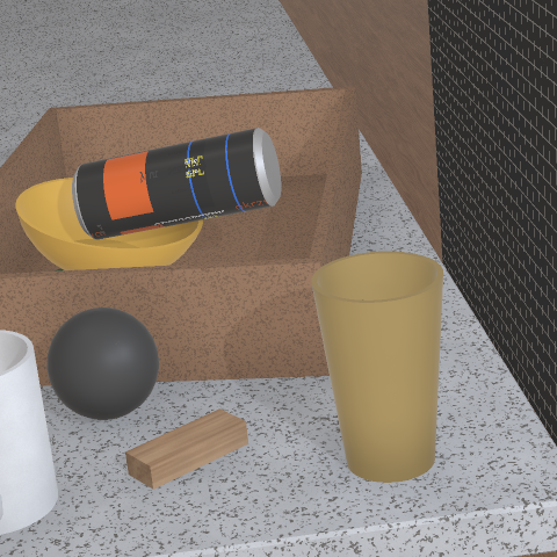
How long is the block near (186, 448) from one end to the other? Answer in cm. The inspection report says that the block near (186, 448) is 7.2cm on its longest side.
7.2 cm
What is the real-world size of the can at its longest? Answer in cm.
Around 13.8 cm
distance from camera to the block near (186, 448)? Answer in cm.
Around 83.2 cm
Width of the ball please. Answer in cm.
Around 6.5 cm
